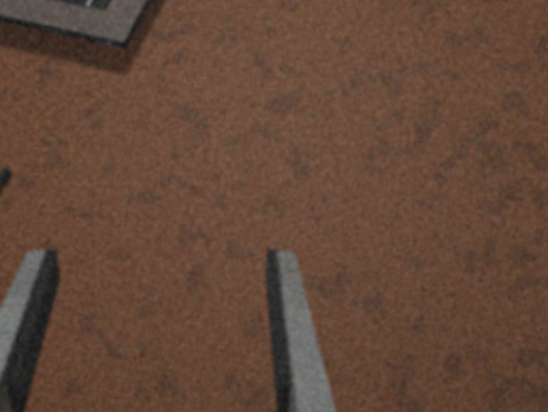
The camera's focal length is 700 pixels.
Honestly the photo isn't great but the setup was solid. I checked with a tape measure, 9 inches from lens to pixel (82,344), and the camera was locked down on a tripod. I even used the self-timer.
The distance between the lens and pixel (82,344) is 9 inches.
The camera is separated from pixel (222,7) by 11 inches.
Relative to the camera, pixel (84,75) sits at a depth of 11 inches.
